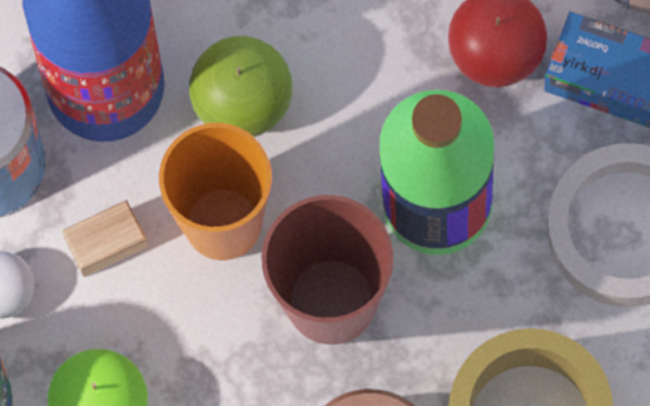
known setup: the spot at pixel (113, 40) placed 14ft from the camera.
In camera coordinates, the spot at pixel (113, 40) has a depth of 14ft.
